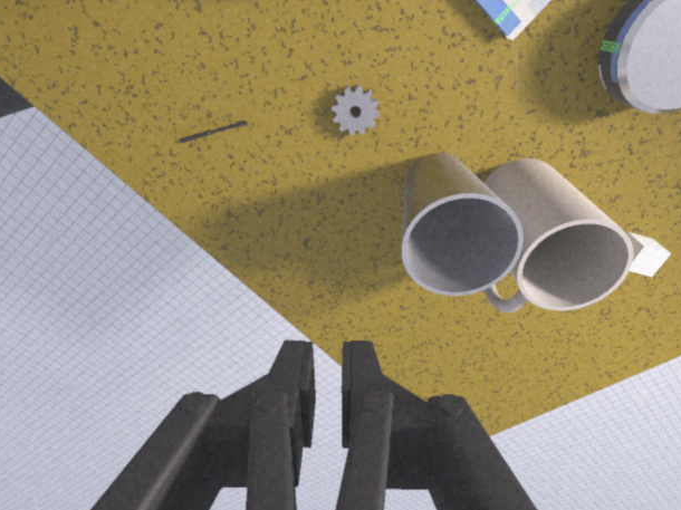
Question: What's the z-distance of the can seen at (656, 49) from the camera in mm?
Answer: 266

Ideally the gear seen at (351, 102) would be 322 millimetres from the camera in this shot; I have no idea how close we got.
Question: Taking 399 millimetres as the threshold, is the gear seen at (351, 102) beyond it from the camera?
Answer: no

